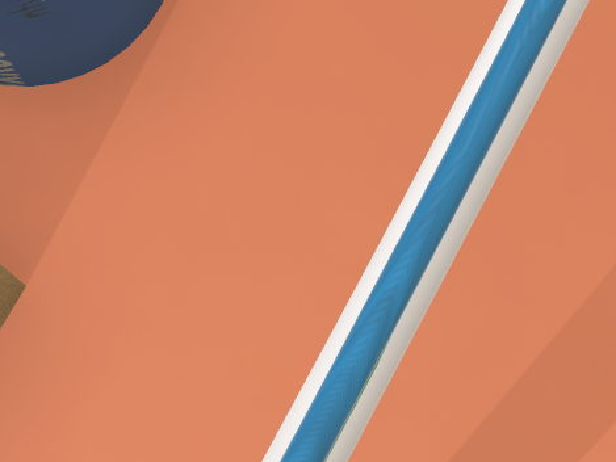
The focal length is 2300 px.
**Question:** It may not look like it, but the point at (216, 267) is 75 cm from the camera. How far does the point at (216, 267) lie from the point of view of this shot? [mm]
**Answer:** 750 mm

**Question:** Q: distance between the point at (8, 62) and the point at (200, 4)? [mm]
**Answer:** 78 mm

